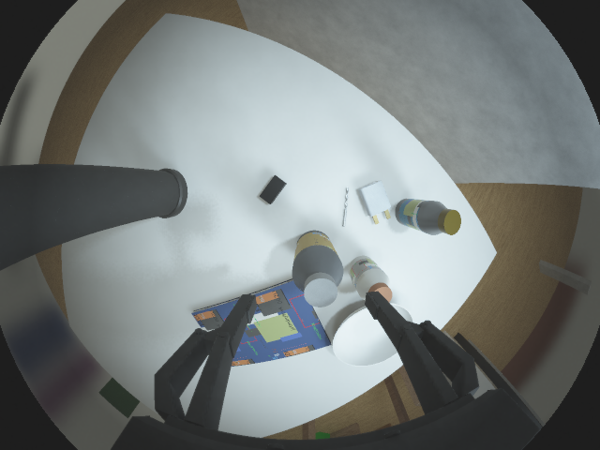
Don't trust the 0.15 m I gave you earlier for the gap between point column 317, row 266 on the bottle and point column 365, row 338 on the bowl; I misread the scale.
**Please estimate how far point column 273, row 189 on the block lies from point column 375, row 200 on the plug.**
0.153 m

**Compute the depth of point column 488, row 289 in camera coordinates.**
1.141 m

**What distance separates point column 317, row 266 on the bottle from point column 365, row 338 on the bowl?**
0.269 m

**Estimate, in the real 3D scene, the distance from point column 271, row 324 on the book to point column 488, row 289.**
2.006 m

